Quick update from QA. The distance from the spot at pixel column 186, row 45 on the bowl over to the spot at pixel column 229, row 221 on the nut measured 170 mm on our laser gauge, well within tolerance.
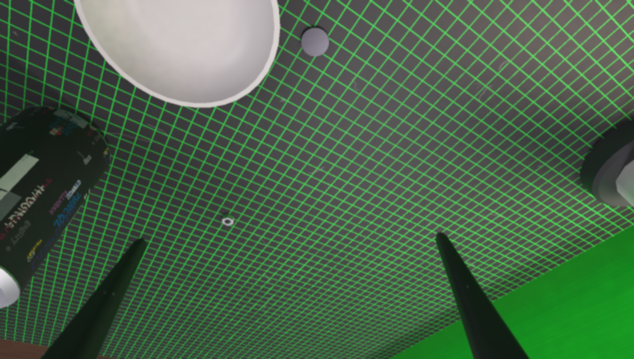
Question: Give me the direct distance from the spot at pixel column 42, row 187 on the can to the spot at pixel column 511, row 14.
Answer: 307 mm

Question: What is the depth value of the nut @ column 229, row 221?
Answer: 327 mm

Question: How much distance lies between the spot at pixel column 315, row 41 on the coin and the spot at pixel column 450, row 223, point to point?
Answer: 231 mm

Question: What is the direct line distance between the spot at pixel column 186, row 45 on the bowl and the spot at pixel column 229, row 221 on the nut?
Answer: 170 mm

